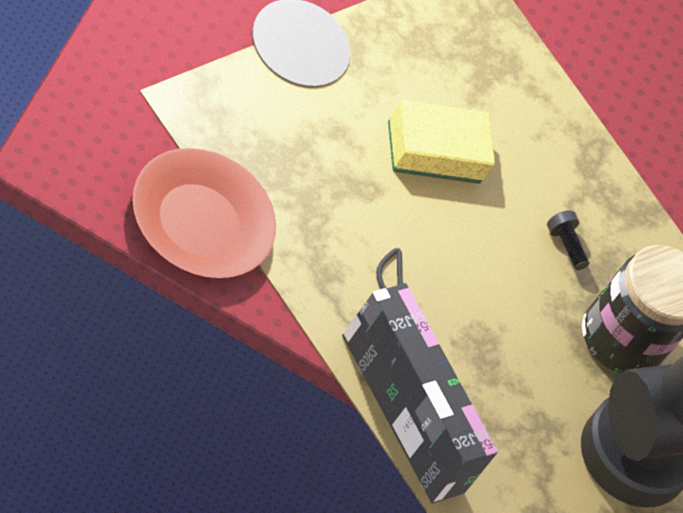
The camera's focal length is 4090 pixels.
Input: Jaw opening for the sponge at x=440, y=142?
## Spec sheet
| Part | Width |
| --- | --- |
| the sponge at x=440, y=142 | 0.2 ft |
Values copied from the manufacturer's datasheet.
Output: 0.2 ft
